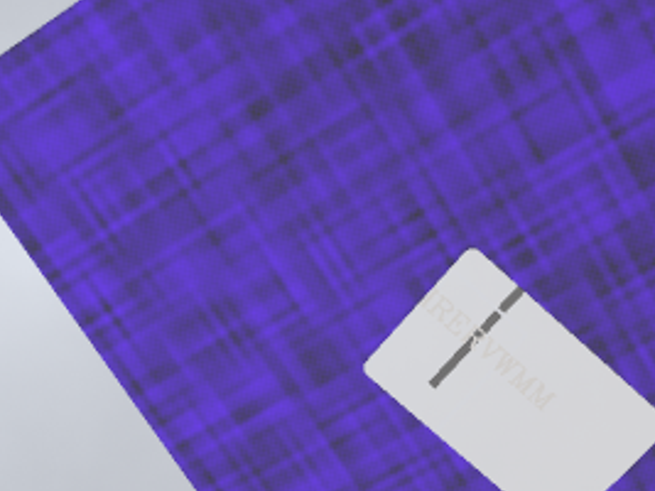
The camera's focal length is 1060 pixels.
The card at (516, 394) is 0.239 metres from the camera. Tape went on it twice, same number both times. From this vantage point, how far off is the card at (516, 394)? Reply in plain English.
0.239 metres.

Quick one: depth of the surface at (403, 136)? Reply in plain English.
The camera is 0.235 metres from the surface at (403, 136).

